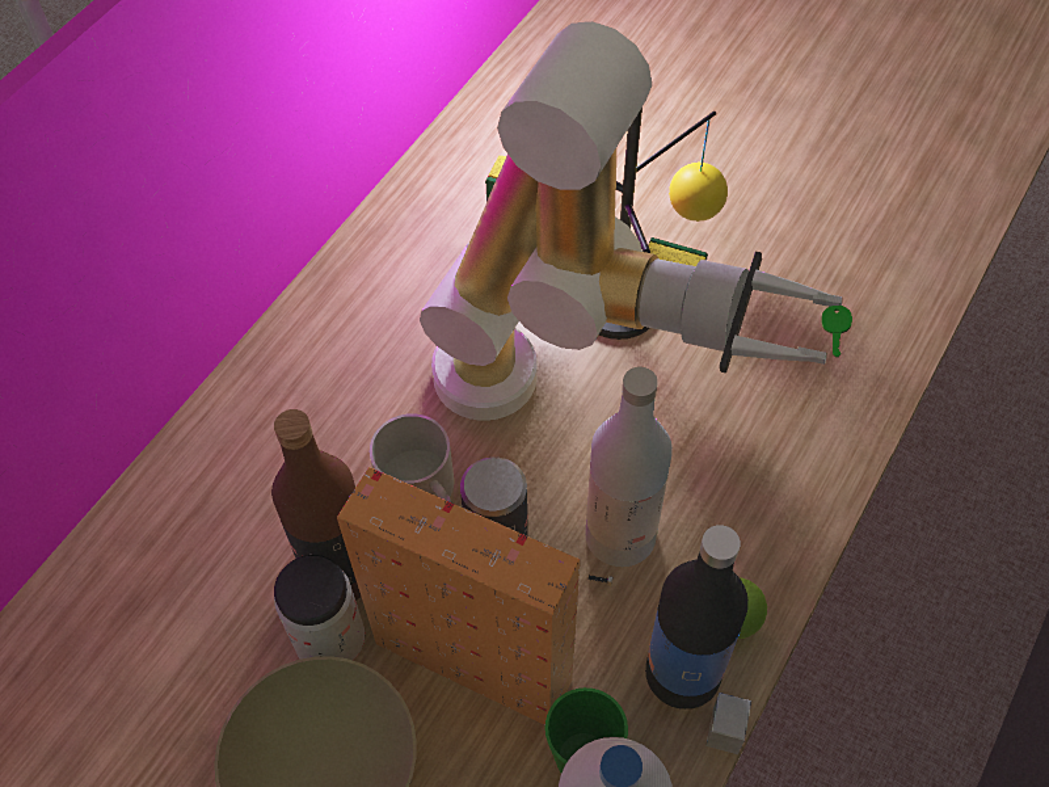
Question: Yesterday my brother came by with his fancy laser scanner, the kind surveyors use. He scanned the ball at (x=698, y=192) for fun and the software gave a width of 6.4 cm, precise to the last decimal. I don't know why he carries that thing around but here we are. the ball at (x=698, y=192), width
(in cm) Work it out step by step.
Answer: Actual size ≈ 6.4 cm, as given
No estimate is needed, so the answer is 6.4 cm.
